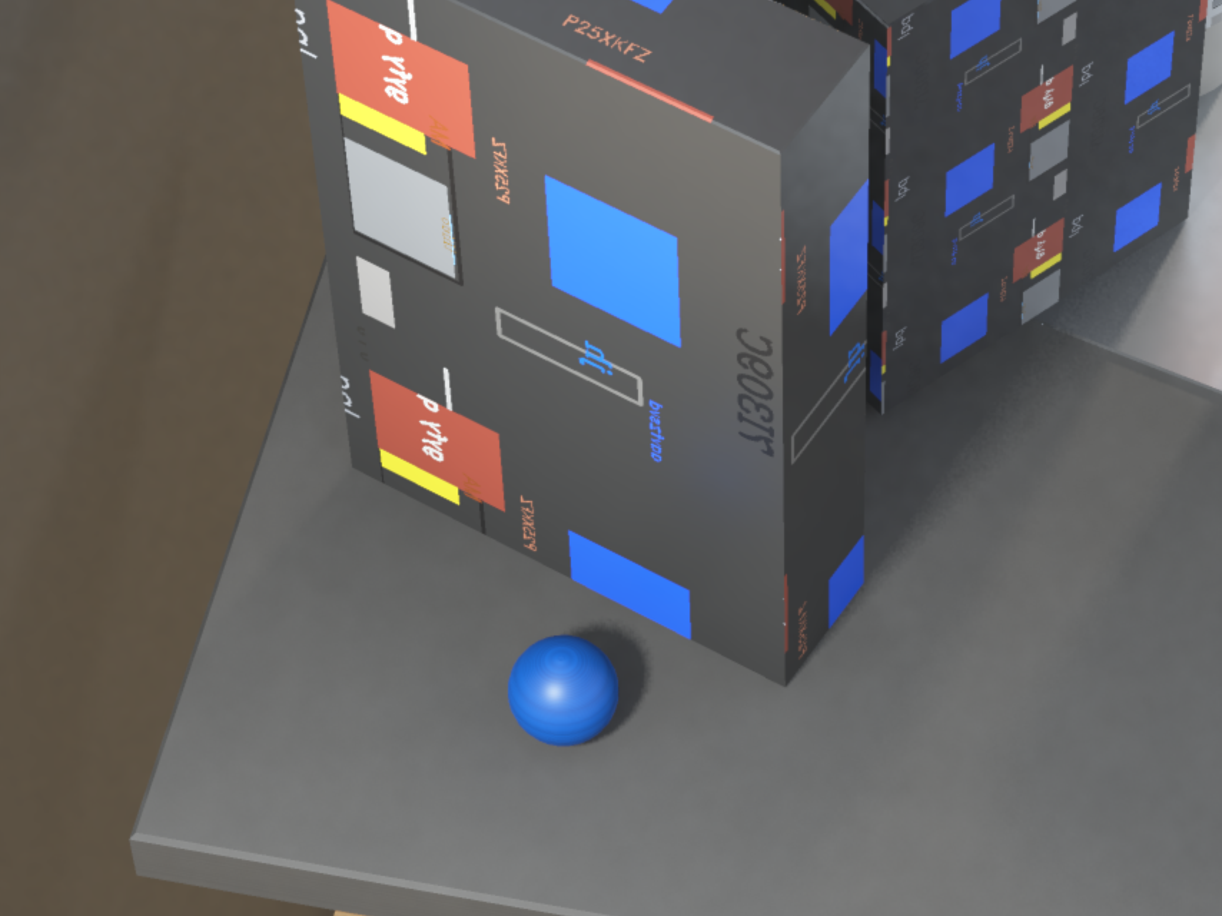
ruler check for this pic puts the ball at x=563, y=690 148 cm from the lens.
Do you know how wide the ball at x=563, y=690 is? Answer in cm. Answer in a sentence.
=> The ball at x=563, y=690 measures 3 cm across.
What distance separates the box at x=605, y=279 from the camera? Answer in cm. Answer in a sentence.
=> The box at x=605, y=279 sits 141 cm from the camera.
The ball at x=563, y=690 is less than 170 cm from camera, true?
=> yes
